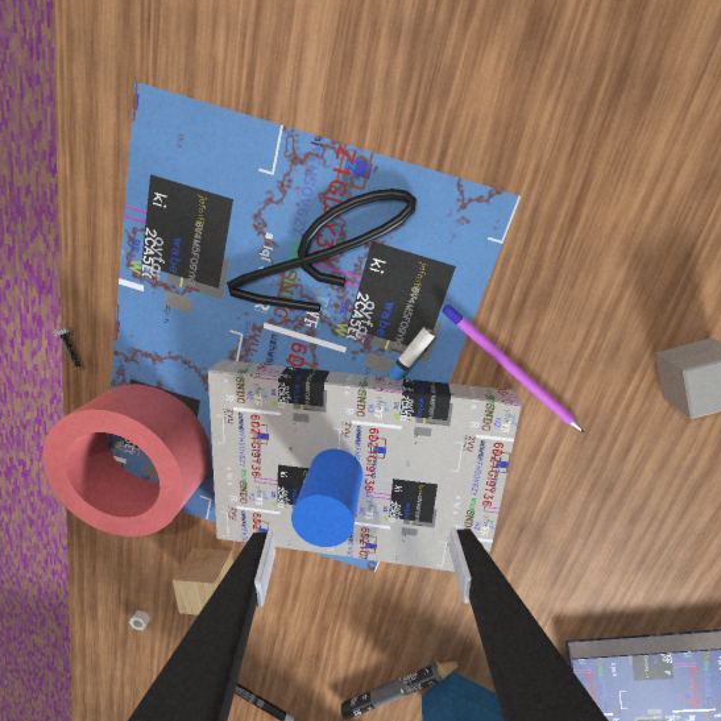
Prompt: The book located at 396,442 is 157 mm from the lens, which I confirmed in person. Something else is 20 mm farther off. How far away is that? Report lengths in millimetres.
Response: 177 mm

